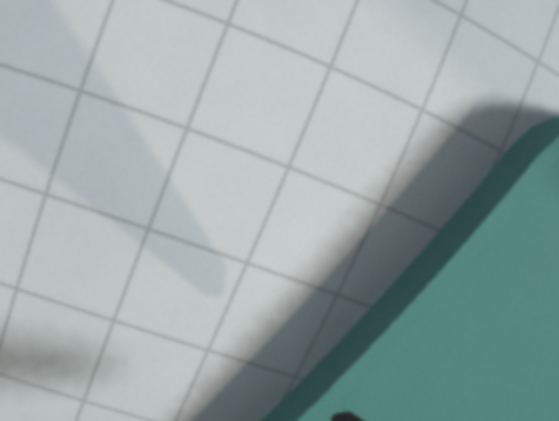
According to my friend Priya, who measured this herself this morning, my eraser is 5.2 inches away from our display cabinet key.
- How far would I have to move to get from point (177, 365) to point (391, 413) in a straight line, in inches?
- 2.5 inches
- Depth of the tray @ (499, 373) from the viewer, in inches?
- 7 inches
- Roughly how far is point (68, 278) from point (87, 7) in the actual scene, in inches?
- 2.5 inches
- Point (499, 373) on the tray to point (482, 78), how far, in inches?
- 3.3 inches
